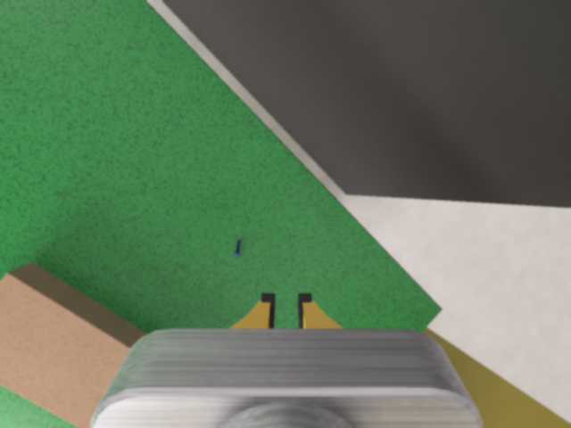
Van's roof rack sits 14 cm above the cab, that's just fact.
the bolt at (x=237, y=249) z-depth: 41.8 cm
